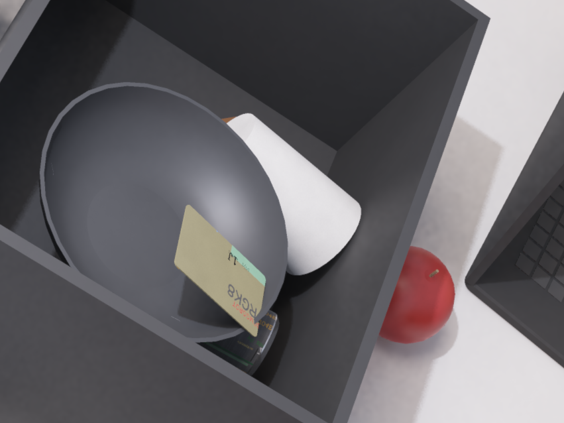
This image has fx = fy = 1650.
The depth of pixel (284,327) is 1251 millimetres.
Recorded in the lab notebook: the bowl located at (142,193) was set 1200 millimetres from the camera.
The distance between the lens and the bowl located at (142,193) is 1200 millimetres.
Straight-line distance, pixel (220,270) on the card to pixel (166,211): 89 millimetres.
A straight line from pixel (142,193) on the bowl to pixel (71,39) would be 244 millimetres long.
